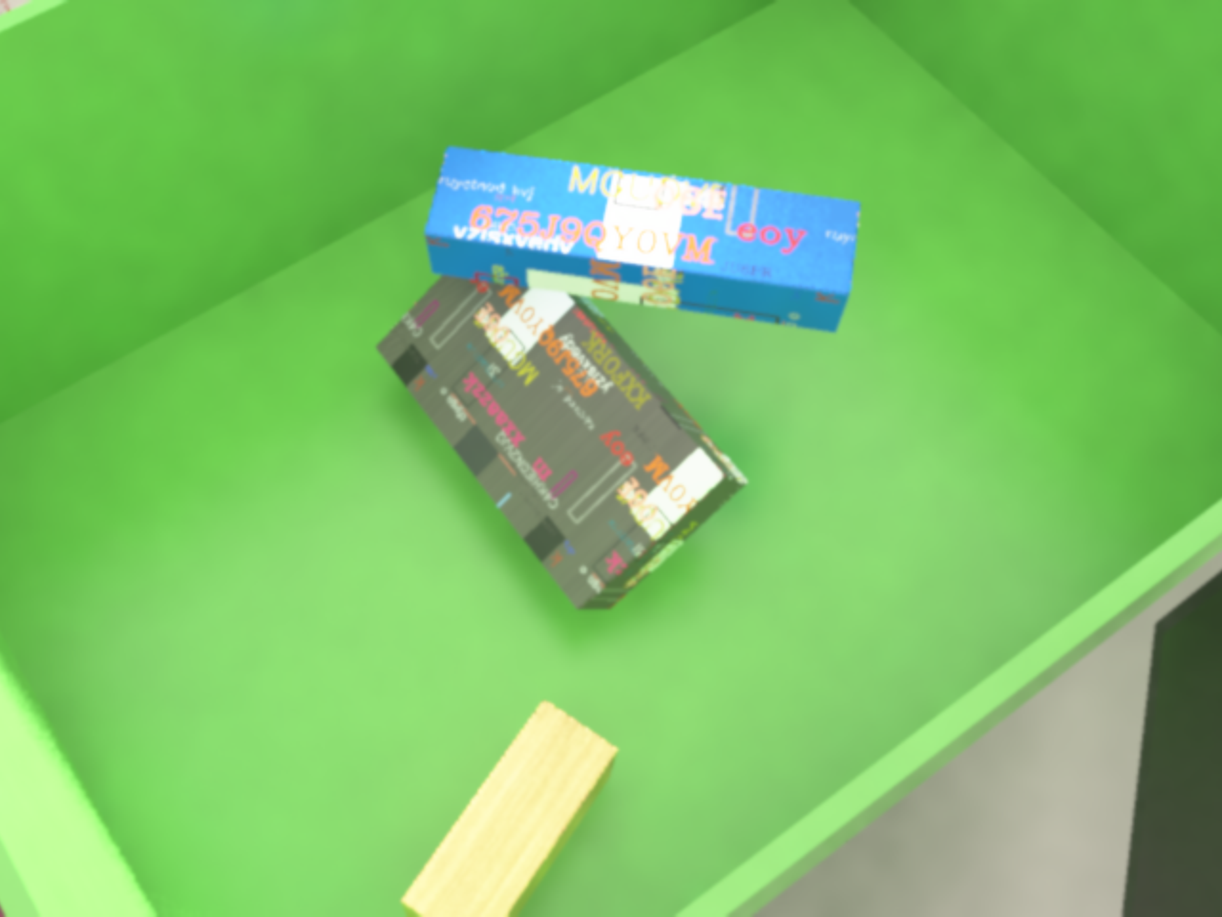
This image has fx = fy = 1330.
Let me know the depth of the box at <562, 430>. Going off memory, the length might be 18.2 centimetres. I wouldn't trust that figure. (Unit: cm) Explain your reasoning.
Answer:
Physical span ≈ 17.1 cm
Edges: (433, 283), (669, 553)
Span in pixels = sqrt((669 - 433)^2 + (553 - 283)^2) = 359 px
Distance from the camera = focal length * physical span / span in pixels = 1330 * 17.1 / 359 = 63.4 cm
